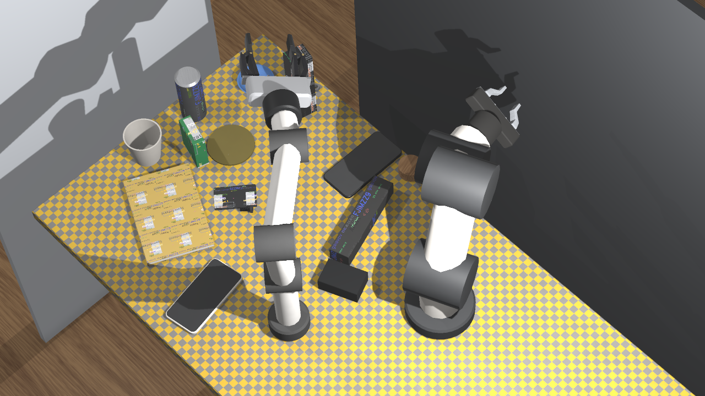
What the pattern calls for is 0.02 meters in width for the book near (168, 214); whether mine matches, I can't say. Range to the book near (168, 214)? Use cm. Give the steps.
True size ≈ 13.6 cm
Endpoints: (135, 223), (201, 204)
Size in pixels = √((201 − 135)² + (223 − 204)²) = 69 px
Focal length ≈ 1700 px
Depth = focal length × true size / size in pixels = 1700 × 13.6 / 69 = 335.1 cm
